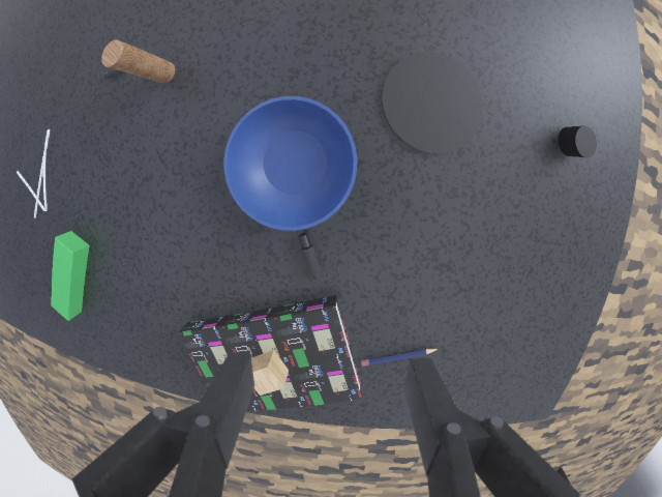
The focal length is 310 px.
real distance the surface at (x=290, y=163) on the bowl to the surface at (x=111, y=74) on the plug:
24.3 cm
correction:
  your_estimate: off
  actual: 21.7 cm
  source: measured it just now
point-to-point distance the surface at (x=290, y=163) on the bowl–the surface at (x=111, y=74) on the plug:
21.7 cm
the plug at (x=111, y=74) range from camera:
22.1 cm
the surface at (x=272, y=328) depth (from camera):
27.2 cm
